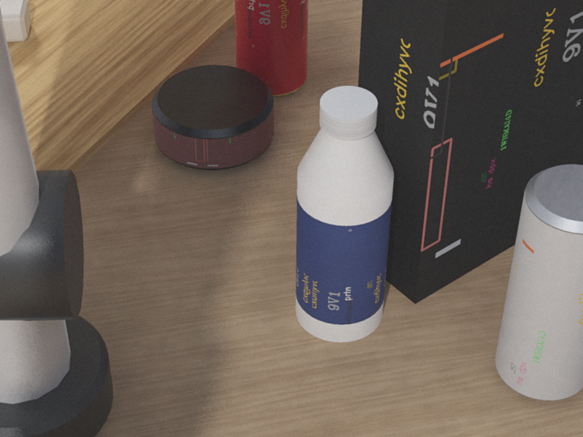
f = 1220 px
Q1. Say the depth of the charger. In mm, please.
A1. Approx. 931 mm

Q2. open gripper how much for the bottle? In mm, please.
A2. Approx. 51 mm

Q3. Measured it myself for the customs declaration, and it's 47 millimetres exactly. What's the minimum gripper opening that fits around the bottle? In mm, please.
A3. 47 mm

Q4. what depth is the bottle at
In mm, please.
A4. Approx. 599 mm

